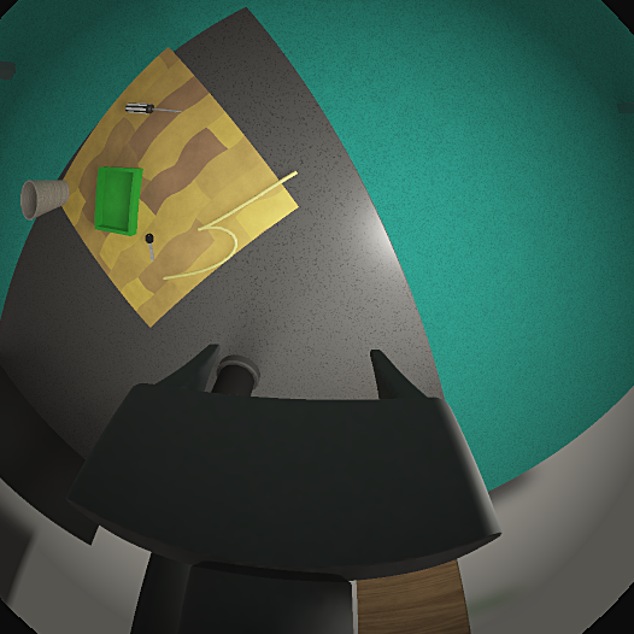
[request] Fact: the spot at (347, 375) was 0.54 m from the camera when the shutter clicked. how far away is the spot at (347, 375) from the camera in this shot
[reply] 0.54 m
